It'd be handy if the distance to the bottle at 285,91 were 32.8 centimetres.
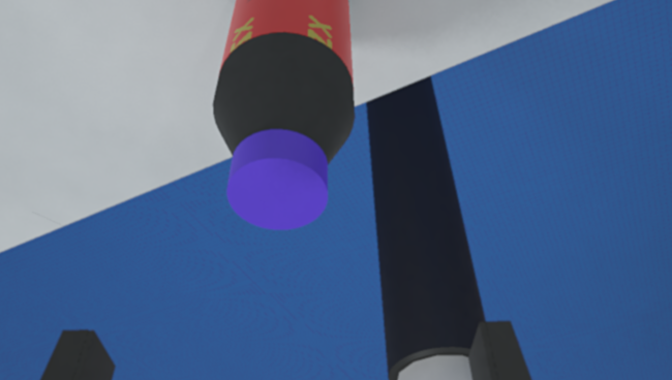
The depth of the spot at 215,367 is 227.4 centimetres.
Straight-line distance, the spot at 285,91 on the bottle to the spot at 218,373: 230.6 centimetres.
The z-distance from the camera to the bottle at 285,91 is 18.1 centimetres.
